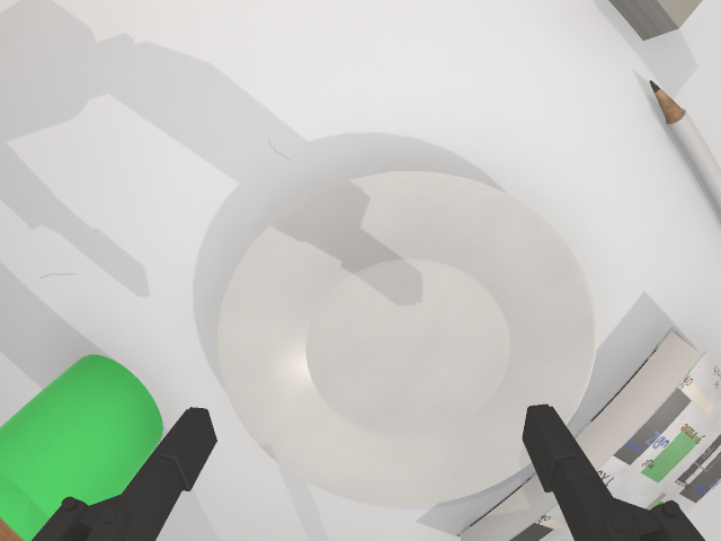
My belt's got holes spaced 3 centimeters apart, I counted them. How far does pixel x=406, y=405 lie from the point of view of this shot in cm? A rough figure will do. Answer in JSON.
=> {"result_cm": 17}
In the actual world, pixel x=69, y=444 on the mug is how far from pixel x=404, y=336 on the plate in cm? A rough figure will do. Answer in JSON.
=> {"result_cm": 15}
